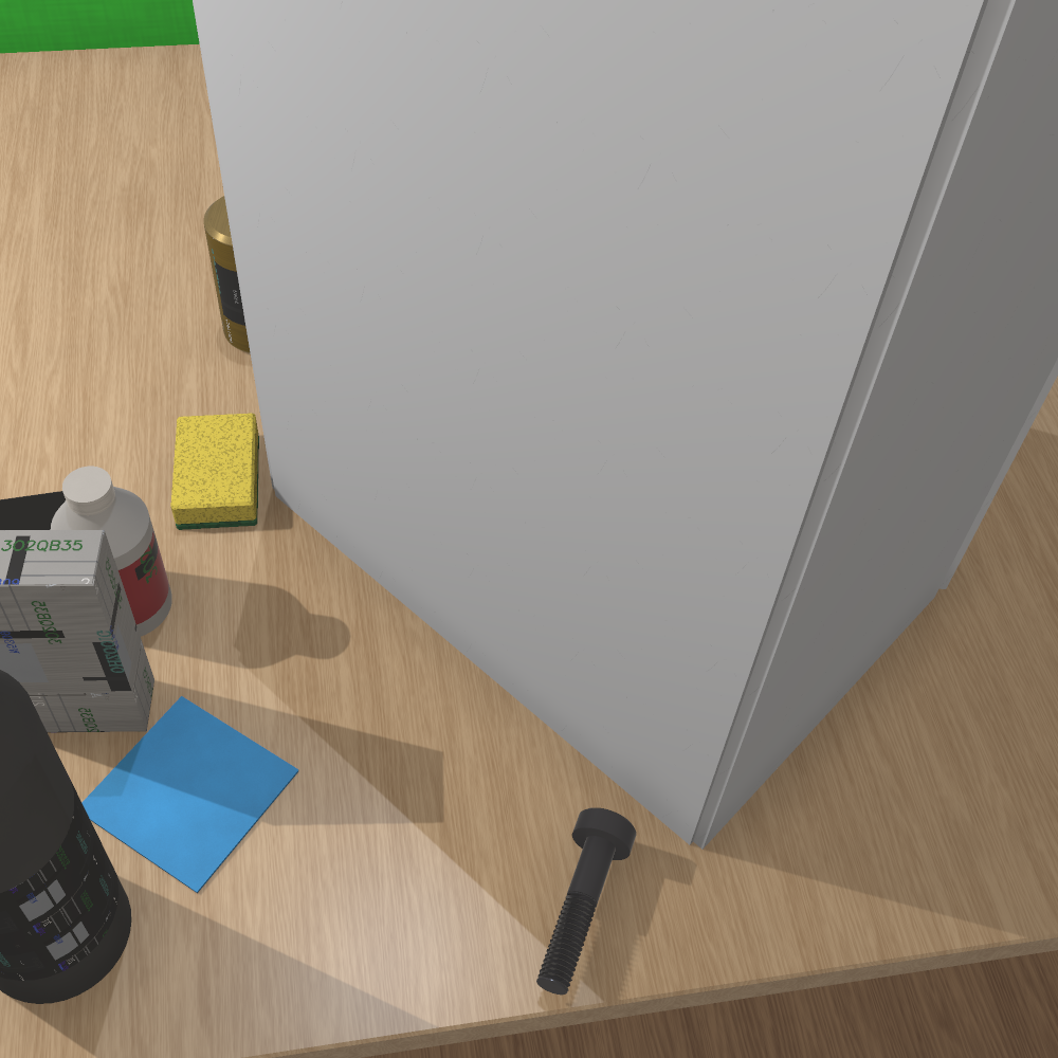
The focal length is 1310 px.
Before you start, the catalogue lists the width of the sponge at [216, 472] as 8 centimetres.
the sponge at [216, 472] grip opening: 8 centimetres
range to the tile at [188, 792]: 110 centimetres
